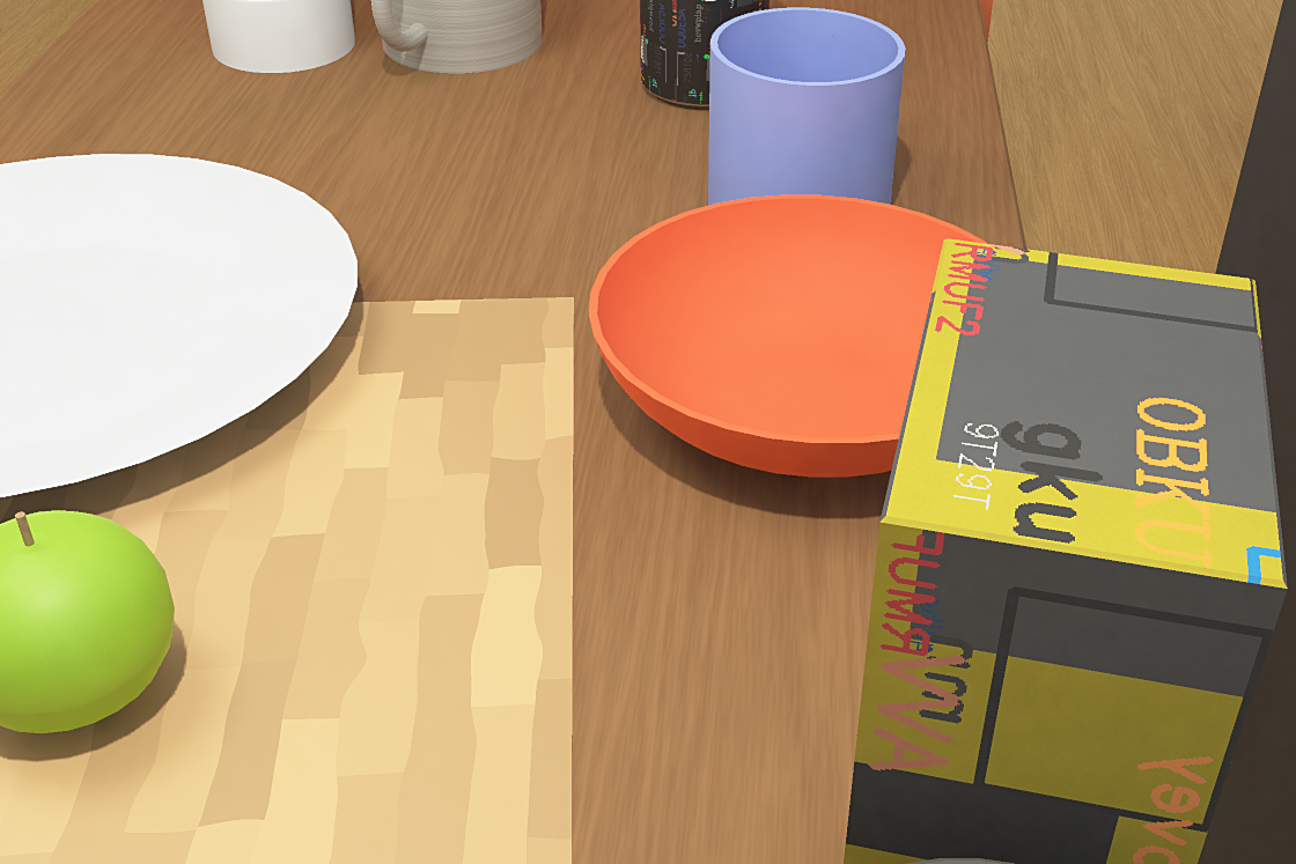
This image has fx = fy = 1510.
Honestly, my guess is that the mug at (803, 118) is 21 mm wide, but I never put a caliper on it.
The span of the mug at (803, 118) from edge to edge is 81 mm.
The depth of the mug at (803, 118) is 625 mm.
